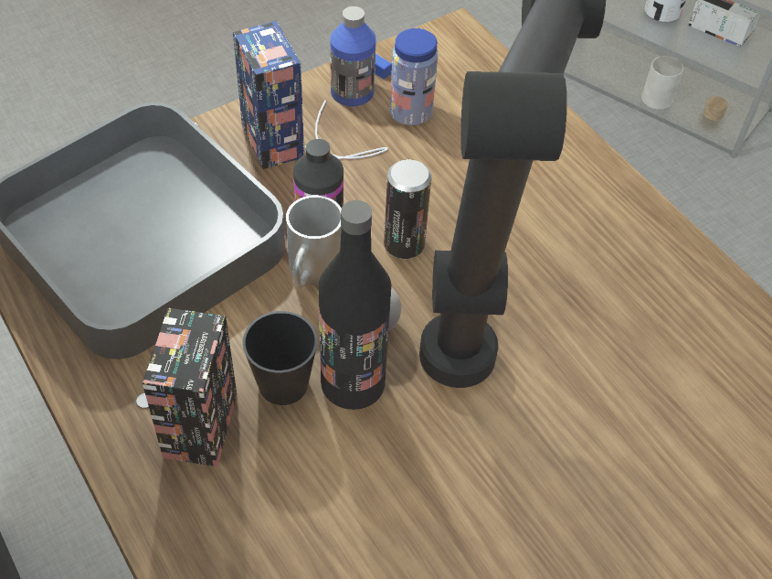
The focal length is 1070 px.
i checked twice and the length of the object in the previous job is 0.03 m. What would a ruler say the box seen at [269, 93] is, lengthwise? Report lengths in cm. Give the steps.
Distance from the camera ≈ 142.3 cm
Opposite edges: (264, 24), (278, 164)
Apparent size = √((278 - 264)² + (164 - 24)²) = 141 px
Physical size = distance from the camera · apparent size / focal length = 142.3 · 141 / 1070 = 18.8 cm
